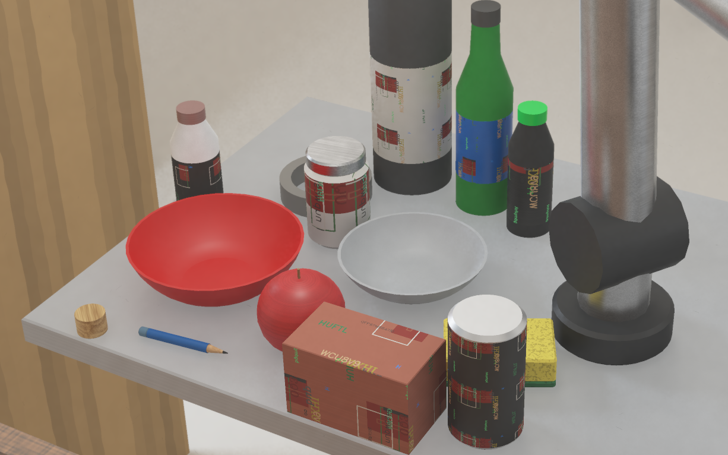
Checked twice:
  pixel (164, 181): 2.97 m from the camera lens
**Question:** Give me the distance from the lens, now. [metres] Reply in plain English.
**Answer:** You said it's 2.97 m.

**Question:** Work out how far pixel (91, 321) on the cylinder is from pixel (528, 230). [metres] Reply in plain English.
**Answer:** 0.45 m

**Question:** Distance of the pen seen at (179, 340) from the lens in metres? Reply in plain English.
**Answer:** The depth is 1.36 m.

